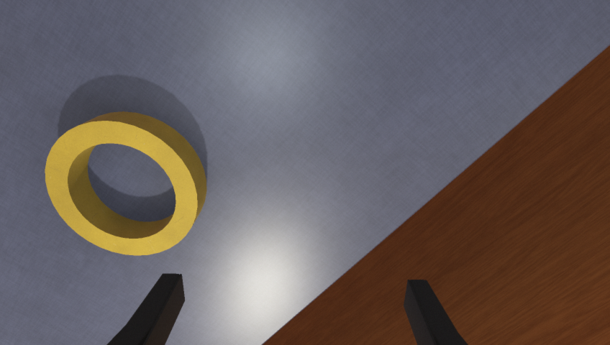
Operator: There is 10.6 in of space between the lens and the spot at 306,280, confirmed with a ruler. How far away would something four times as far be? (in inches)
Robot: 42.4 in
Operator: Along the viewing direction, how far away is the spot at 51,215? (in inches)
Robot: 9.9 in
